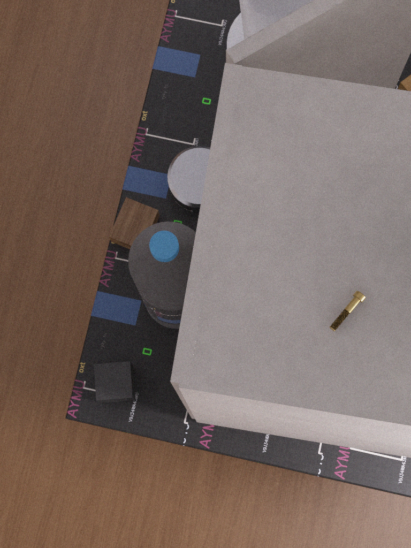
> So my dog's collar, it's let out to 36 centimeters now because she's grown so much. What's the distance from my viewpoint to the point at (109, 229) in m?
2.118
